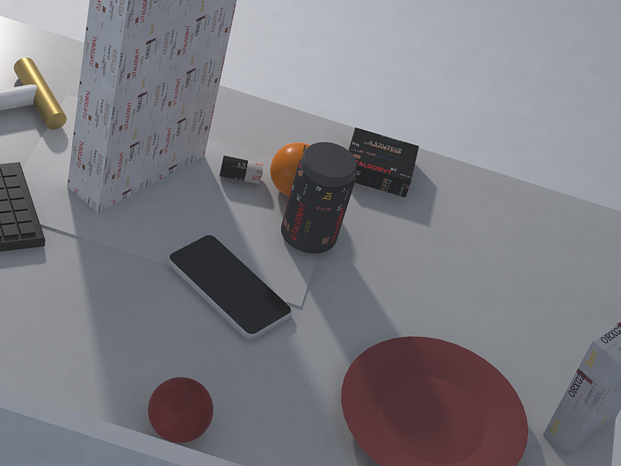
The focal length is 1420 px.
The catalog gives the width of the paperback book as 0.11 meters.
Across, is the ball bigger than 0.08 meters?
No.
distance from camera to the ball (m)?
1.41
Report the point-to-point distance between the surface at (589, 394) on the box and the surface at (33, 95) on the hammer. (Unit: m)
0.77
